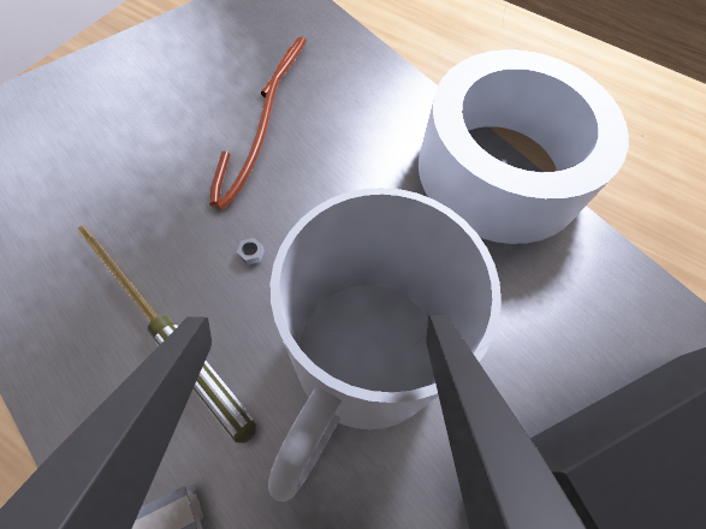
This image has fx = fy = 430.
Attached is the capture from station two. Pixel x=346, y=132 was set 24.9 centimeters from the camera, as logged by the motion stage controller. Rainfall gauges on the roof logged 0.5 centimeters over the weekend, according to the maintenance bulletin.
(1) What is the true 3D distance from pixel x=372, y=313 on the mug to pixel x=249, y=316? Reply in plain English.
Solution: It comes to 5.6 centimeters.
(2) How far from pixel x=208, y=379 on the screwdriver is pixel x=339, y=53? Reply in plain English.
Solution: I get 21.3 centimeters.
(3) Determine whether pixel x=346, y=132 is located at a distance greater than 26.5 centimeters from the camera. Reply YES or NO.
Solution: NO
